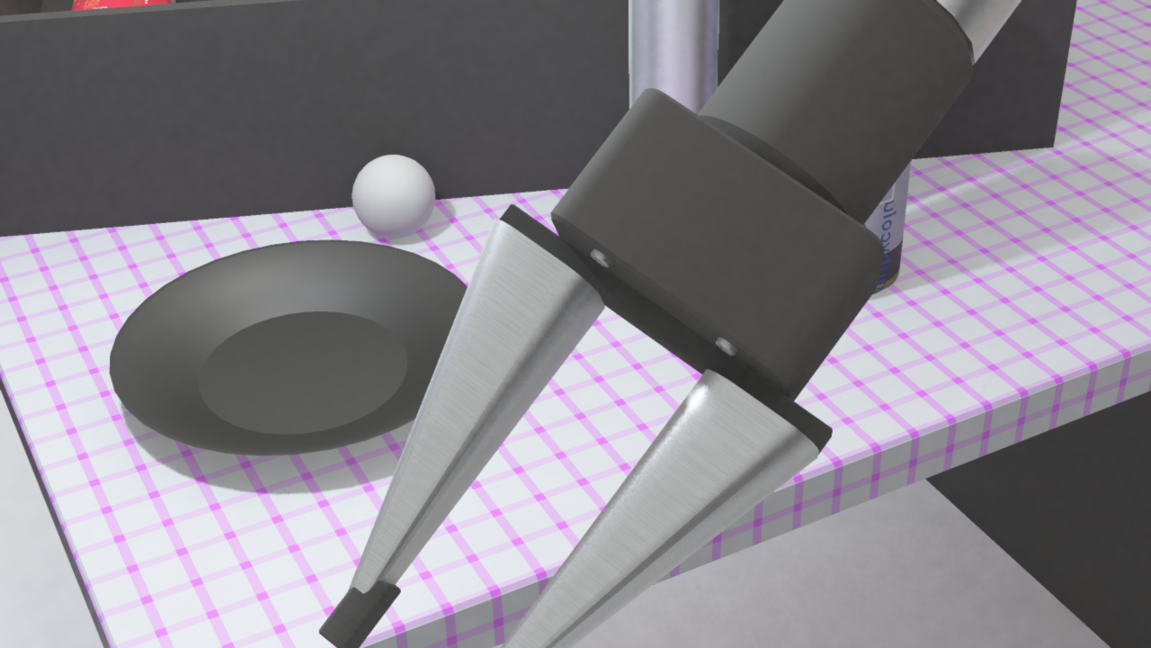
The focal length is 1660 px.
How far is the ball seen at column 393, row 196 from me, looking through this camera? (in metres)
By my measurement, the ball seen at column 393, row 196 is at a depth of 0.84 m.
0.84 m

